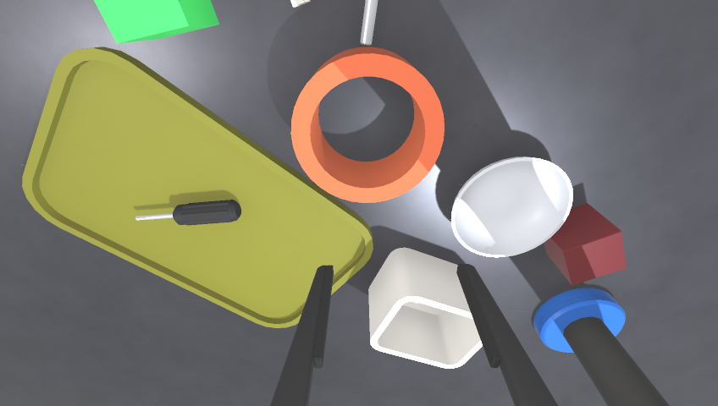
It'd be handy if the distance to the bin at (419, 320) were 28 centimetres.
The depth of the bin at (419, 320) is 34 centimetres.
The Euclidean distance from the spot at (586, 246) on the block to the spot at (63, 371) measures 65 centimetres.
